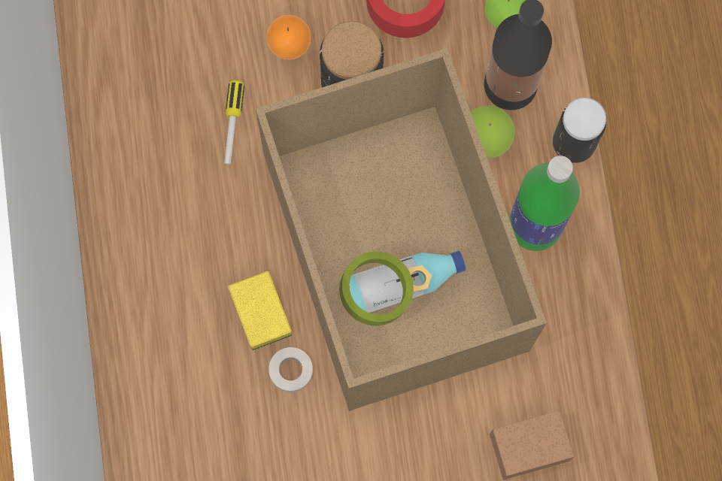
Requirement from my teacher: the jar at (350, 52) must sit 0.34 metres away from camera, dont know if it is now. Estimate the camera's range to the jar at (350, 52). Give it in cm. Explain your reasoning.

True span ≈ 8.3 cm
Opposite edges: (320, 58), (379, 39)
Span in the image = sqrt((379 - 320)^2 + (58 - 39)^2) = 62 px
Focal length ≈ 1770 px
Depth = focal length * true span / span in the image = 1770 * 8.3 / 62 = 237.0 cm
